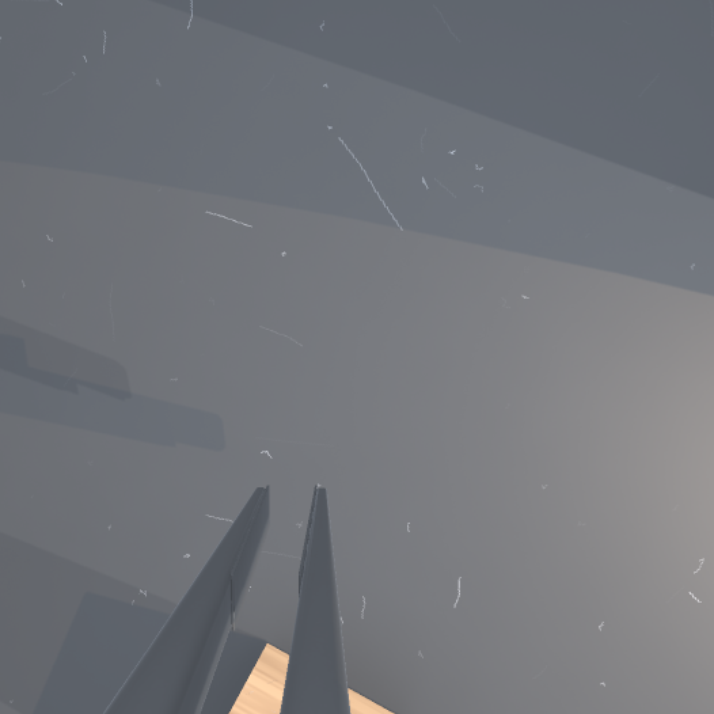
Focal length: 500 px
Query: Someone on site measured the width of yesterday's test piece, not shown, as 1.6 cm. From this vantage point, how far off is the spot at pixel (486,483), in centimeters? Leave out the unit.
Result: 17
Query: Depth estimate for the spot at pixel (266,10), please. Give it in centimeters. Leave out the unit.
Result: 17.6
